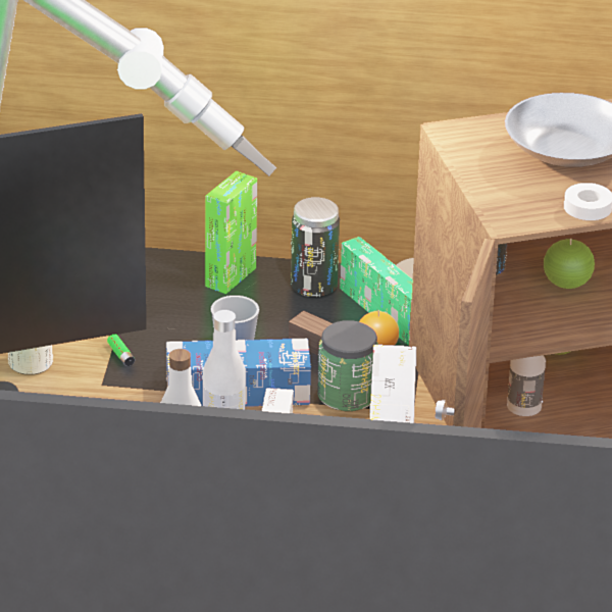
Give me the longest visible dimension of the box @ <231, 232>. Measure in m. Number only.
0.18
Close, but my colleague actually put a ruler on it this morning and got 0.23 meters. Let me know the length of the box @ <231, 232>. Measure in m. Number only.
0.23
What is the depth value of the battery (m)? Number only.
5.2
